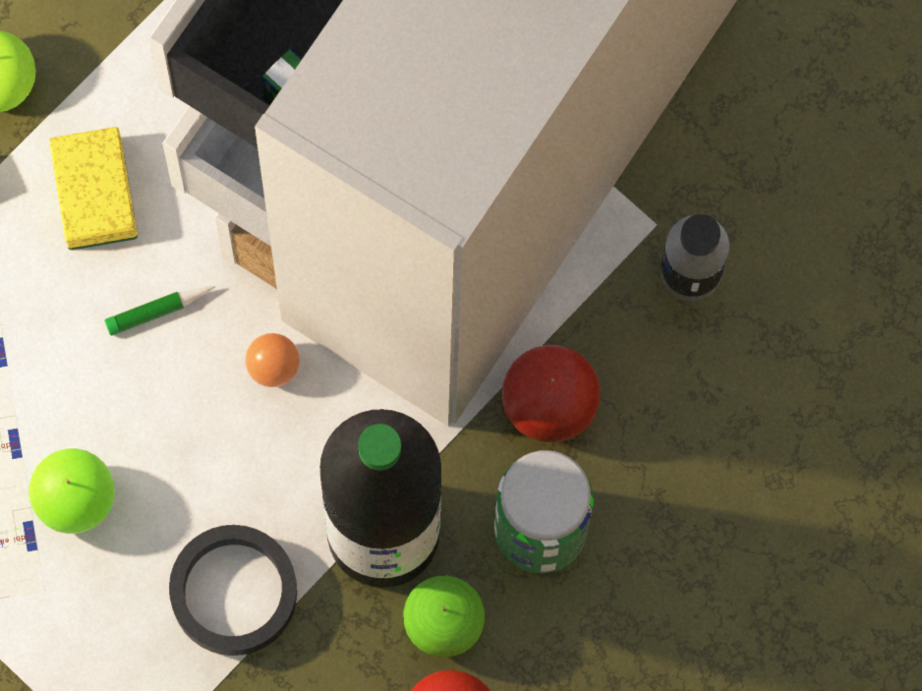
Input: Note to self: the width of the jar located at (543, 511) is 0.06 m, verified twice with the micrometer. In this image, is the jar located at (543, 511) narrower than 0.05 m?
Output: No.
